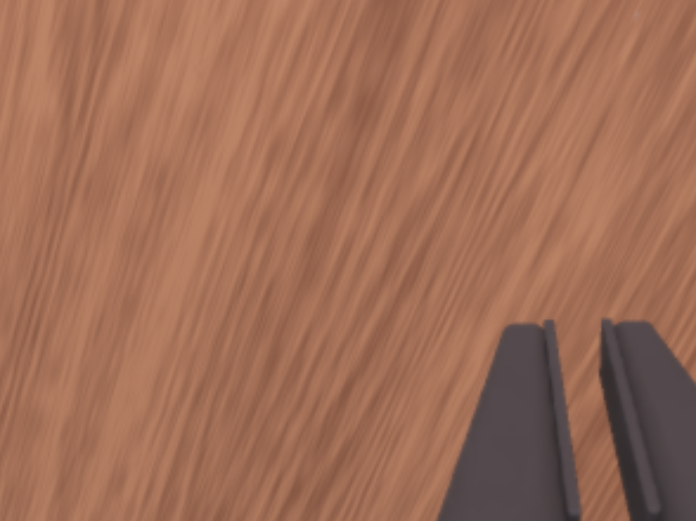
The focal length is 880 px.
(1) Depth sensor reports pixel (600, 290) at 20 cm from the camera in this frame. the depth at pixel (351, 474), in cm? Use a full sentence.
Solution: Relative to the camera, pixel (351, 474) sits at a depth of 23.6 cm.
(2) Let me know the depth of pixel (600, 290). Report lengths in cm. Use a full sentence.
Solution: The scene depth at pixel (600, 290) is 20 cm.
